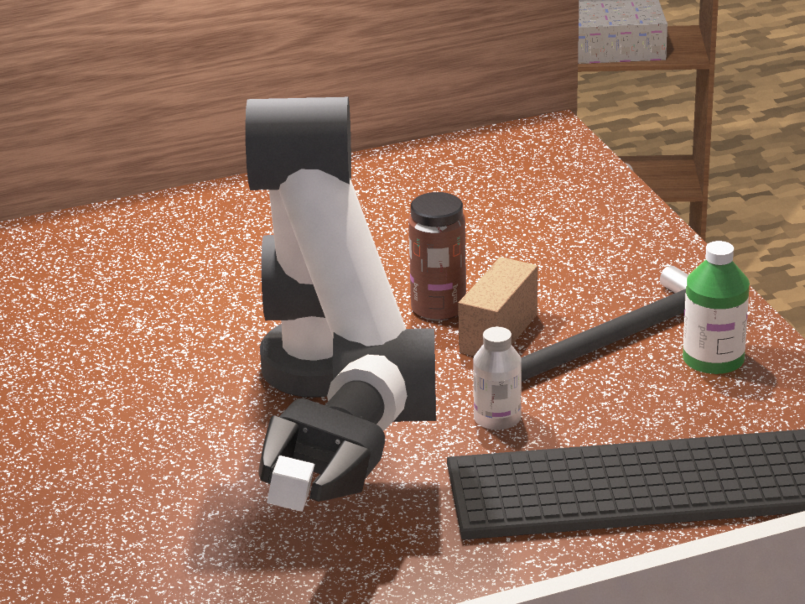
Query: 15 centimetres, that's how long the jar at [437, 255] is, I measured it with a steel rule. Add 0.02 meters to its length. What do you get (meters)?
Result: 0.17 meters
